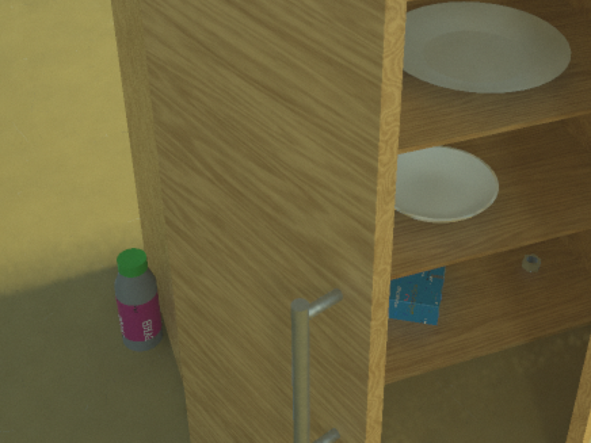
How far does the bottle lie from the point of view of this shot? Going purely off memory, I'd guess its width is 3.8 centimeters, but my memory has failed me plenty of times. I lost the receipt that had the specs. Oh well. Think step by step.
True size ≈ 4.1 cm
Opposite edges: (117, 302), (158, 296)
Apparent size = √((158 - 117)² + (302 - 296)²) = 41 px
Focal length ≈ 940 px
Depth = focal length × true size / apparent size = 940 × 4.1 / 41 = 94.0 cm
